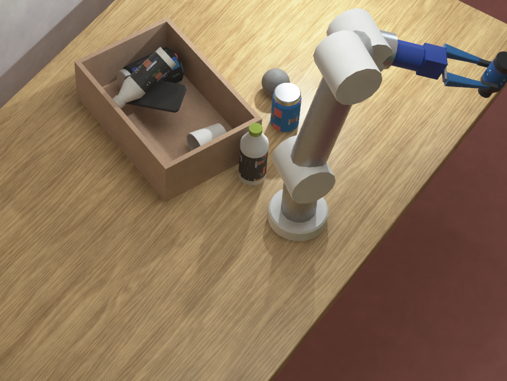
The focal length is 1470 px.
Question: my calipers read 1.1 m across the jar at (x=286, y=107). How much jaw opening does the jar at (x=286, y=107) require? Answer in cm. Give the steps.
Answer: 1.1 m can't be right, so I'll go by the picture.
Depth ~ 336.1 cm
Endpoints: (272, 106), (300, 108)
Span in the image = sqrt((300 - 272)**2 + (108 - 106)**2) = 28 px
Actual span = depth * span in the image / focal length = 336.1 * 28 / 1470 = 6.4 cm
